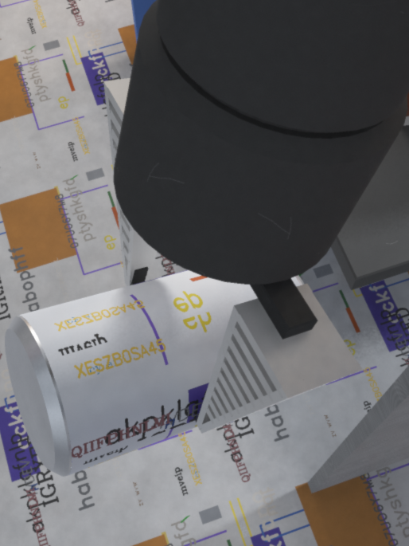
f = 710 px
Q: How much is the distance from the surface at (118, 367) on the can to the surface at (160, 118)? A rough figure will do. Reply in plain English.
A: The Euclidean distance from the surface at (118, 367) on the can to the surface at (160, 118) measures 5 in.
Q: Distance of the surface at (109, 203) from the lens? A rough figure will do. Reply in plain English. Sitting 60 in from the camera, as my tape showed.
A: The distance between the lens and the surface at (109, 203) is 60 in.
